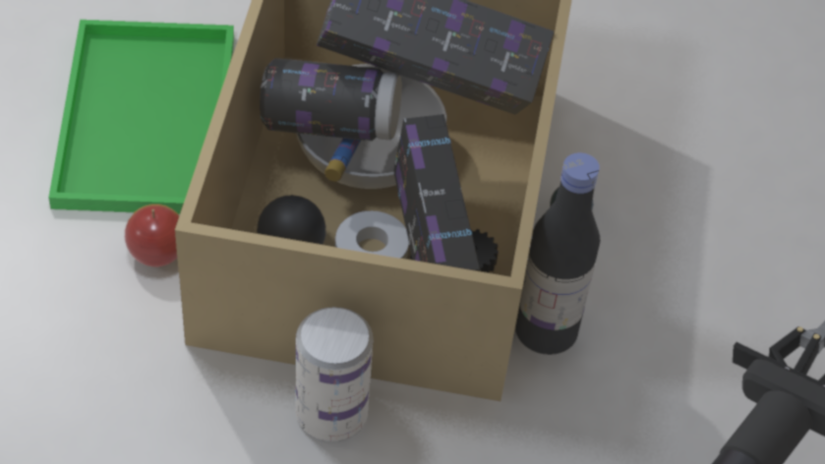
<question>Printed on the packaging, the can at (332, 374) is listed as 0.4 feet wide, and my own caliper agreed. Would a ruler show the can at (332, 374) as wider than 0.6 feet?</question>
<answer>No</answer>
